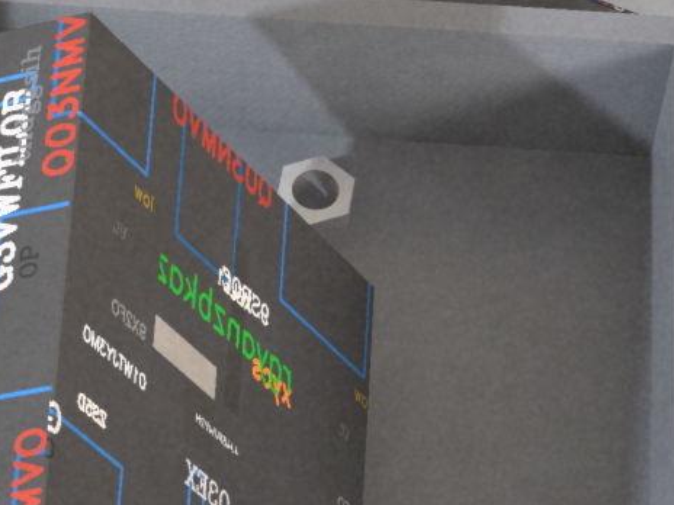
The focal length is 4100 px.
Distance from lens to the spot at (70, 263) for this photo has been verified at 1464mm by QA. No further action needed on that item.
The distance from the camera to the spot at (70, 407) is 1446mm.
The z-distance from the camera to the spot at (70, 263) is 1464mm.
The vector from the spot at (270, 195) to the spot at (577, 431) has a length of 191mm.
